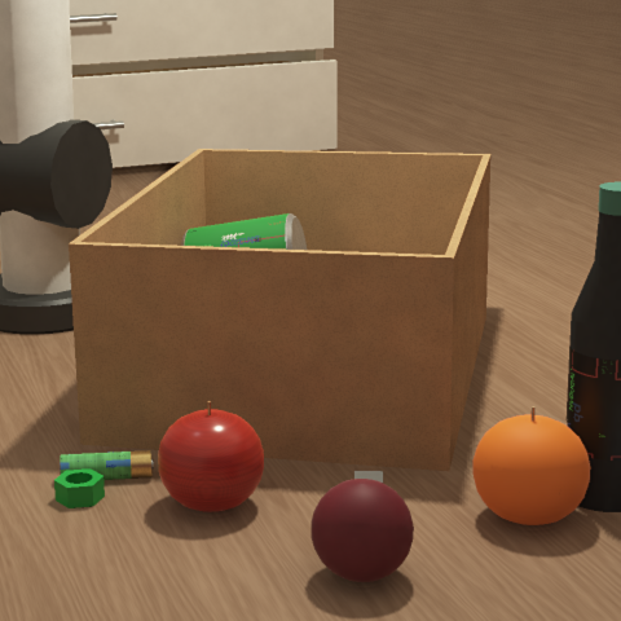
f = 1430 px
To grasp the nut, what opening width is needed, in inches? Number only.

1.4

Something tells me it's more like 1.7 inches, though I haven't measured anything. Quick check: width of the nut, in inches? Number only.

1.4

